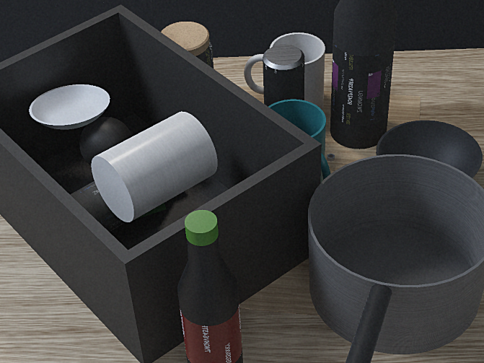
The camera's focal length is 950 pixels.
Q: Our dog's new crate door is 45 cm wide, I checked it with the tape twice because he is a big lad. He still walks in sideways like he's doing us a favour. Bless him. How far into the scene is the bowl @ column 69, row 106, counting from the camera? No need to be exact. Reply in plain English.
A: Around 121 cm.
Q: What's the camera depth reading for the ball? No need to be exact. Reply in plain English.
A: Close to 115 cm.
